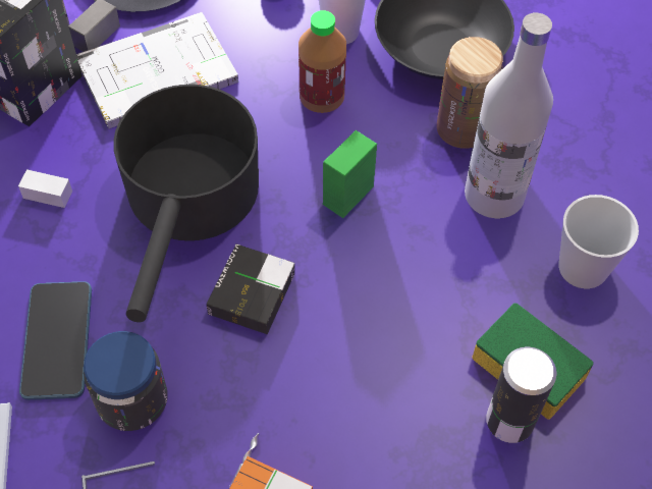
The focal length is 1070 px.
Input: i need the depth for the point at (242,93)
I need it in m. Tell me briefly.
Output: Around 1.424 meters.
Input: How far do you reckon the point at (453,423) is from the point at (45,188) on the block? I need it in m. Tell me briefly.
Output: The distance is about 0.567 meters.
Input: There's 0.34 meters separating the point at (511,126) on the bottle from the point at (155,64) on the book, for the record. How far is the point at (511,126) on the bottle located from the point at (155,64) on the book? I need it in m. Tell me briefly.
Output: Straight line: 0.34 meters.
